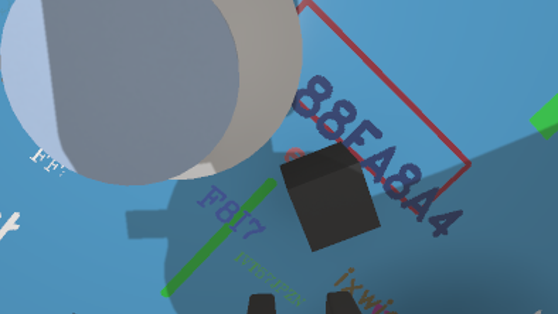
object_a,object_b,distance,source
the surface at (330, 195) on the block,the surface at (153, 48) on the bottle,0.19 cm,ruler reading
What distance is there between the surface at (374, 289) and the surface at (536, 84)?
My estimate is 13.2 cm.
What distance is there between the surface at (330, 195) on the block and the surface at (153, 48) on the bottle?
Roughly 13.1 cm. The 0.19 cm figure must have the wrong number or unit.
